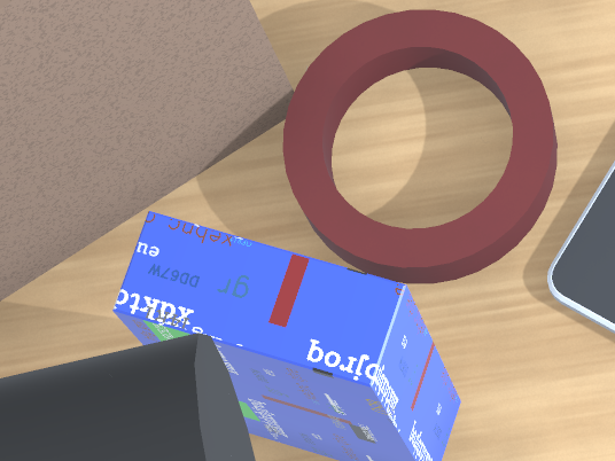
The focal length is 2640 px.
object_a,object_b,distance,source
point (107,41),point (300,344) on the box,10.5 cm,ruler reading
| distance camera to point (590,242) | 78.1 cm |
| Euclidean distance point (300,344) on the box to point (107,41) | 10.5 cm |
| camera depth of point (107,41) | 70.4 cm |
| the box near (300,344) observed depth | 65.7 cm |
